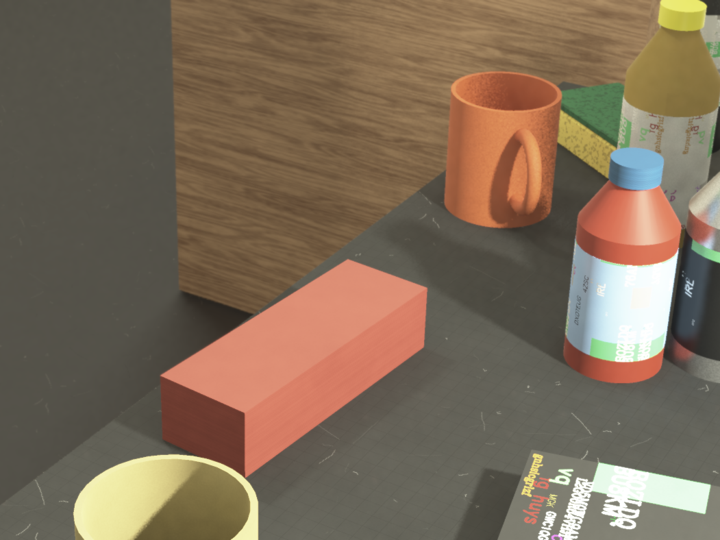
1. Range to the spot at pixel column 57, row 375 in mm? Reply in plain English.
Roughly 2376 mm from the viewpoint.
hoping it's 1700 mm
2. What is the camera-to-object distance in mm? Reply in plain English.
Around 2376 mm.
